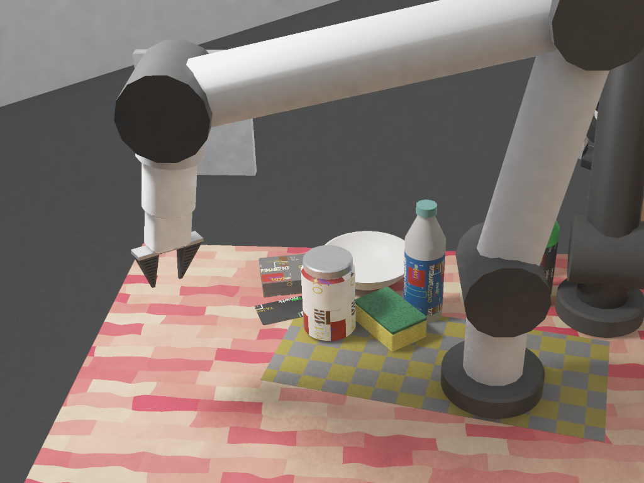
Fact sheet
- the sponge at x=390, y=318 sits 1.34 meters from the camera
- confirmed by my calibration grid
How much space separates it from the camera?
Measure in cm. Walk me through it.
Depth ≈ 134.0 cm (given)
Answer: 134.0 cm
